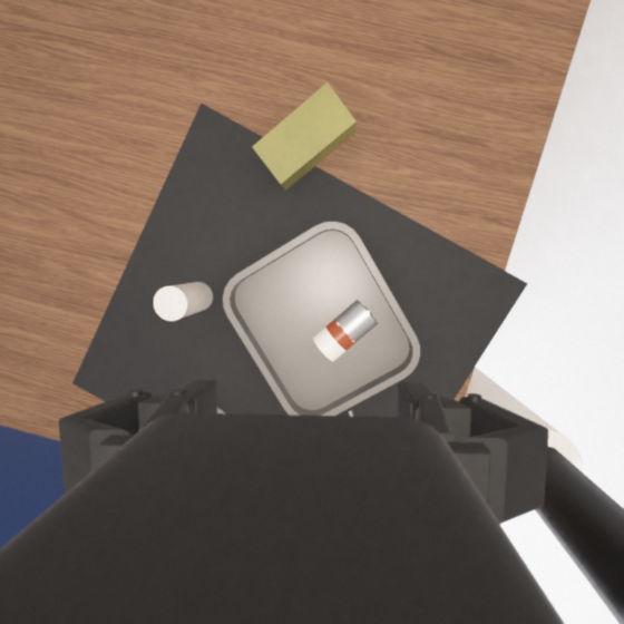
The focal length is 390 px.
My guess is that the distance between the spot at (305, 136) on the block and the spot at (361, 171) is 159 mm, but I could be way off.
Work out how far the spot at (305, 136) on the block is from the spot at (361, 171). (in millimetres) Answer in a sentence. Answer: My estimate is 69 mm.
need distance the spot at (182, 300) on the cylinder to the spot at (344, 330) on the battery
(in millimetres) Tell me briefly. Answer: About 157 mm apart.
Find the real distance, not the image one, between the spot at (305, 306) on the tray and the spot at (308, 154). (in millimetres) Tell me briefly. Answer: Looks like 152 mm.
